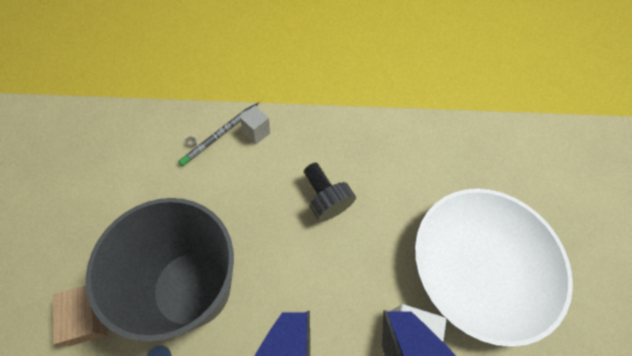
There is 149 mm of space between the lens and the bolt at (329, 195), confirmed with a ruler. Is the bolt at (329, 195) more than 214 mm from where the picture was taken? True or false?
False
